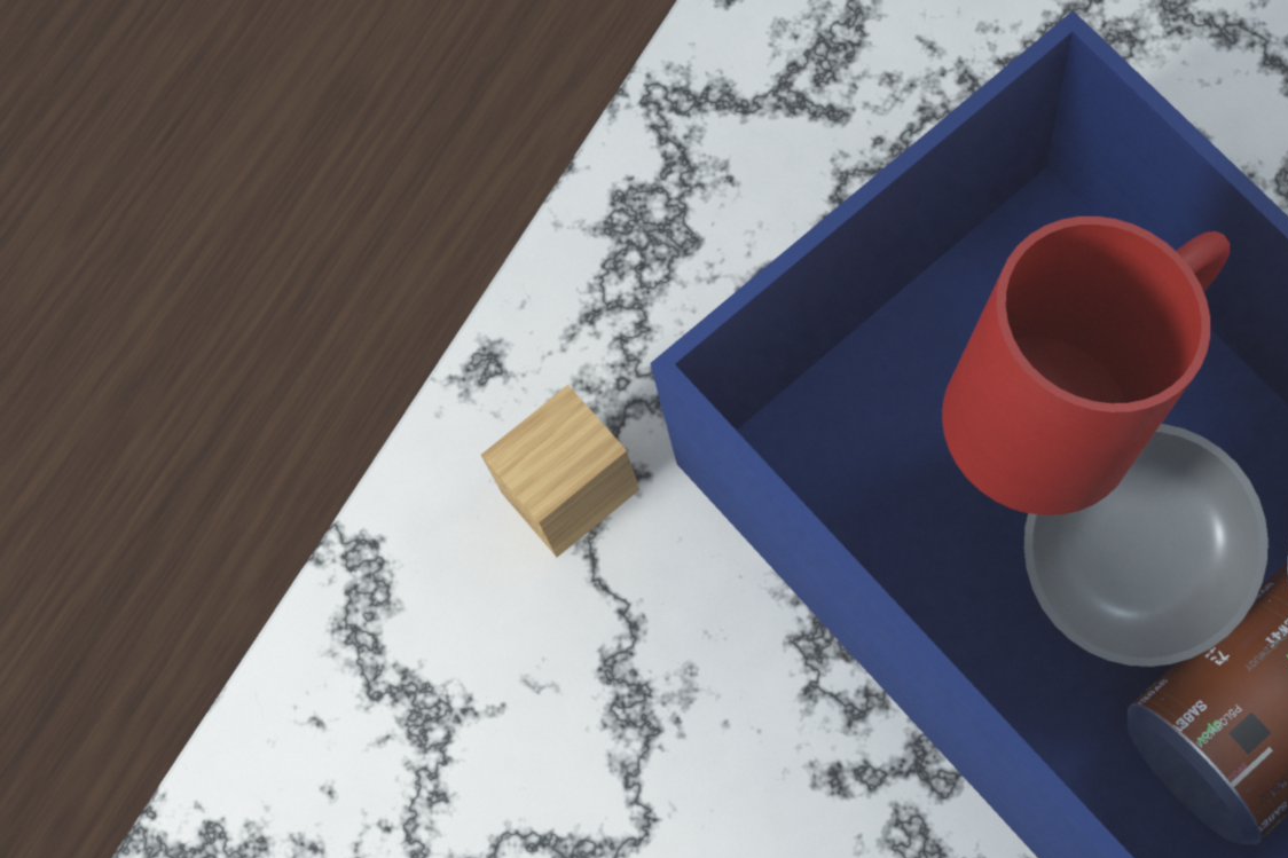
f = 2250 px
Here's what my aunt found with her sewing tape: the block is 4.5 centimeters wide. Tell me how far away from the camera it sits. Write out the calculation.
Real span ≈ 4.5 cm (as stated)
Opposite edges: (514, 509), (609, 431)
Span in pixels = sqrt((609 - 514)^2 + (509 - 431)^2) = 123 px
Distance = focal length * real span / span in pixels = 2250 * 4.5 / 123 = 82.3 cm
